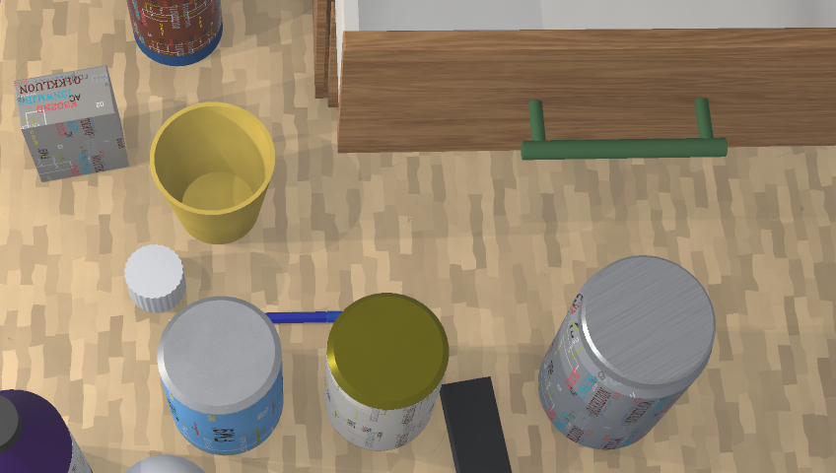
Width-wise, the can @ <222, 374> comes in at 7cm.
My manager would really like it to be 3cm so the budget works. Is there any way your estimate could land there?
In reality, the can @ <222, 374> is 7cm wide.
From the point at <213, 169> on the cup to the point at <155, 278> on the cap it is 10cm.
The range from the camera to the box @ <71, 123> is 94cm.
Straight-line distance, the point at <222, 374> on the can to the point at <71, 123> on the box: 21cm.
